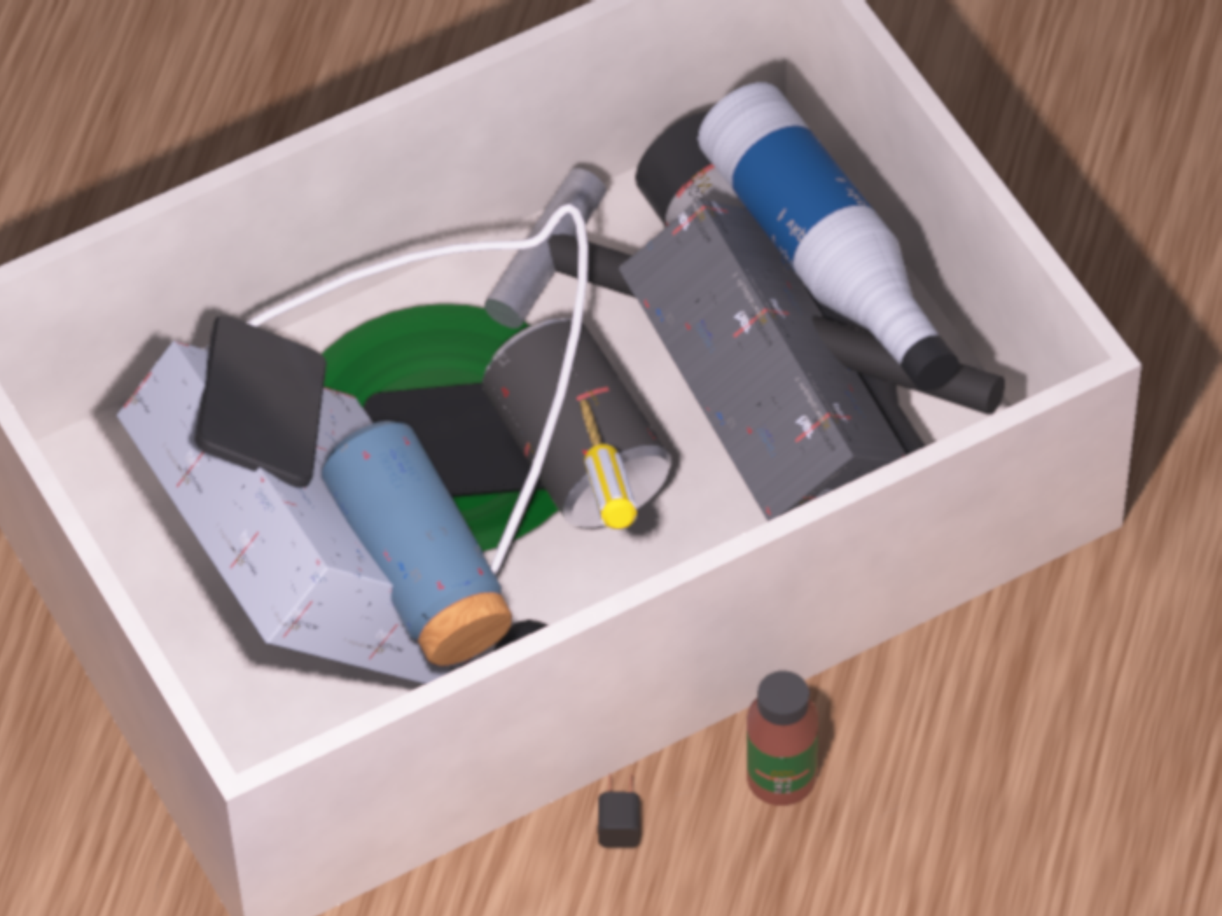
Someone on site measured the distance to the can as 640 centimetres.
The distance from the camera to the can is 640 centimetres.
